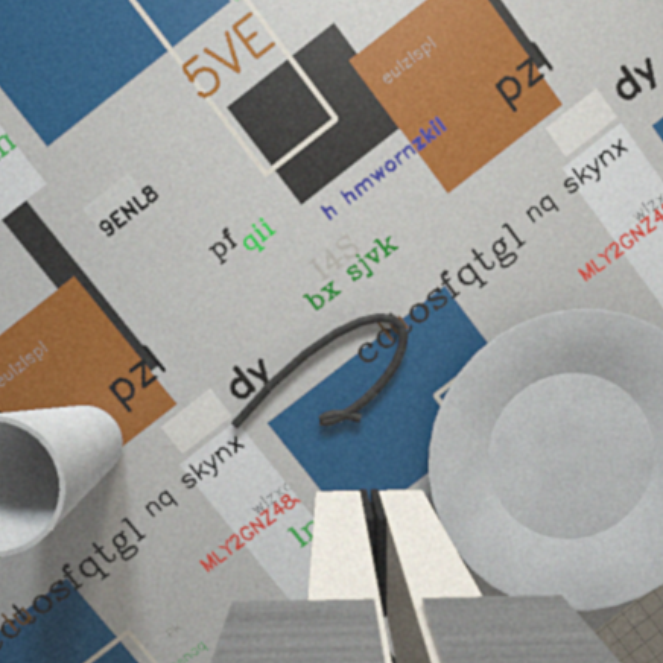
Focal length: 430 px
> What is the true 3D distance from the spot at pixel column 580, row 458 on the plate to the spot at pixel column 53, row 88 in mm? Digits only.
462
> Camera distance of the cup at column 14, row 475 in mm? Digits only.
281
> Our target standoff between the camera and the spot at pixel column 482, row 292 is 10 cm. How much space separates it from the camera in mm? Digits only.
316
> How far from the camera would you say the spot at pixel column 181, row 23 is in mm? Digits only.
313
